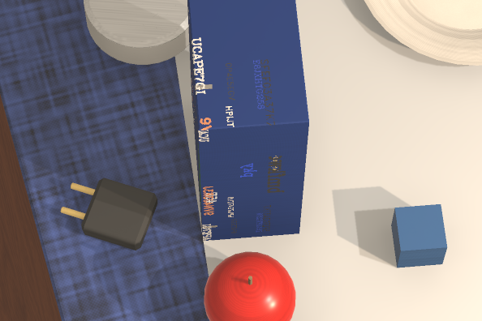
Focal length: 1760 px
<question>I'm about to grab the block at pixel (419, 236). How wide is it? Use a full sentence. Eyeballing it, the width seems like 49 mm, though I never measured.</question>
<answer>The width across the block at pixel (419, 236) works out to 35 mm.</answer>
